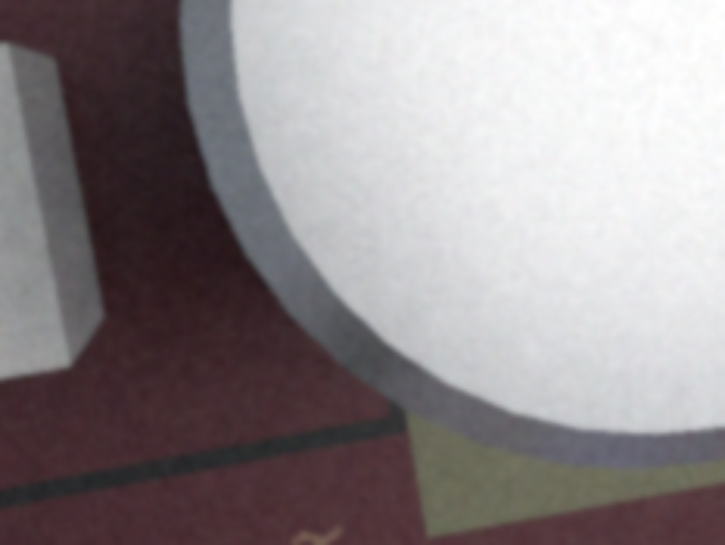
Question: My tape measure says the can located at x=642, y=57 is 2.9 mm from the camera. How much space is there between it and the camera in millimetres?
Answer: 2.9 mm can't be right. It looks like about 100 mm.

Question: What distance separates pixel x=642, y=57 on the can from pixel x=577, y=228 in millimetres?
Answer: 14 mm.

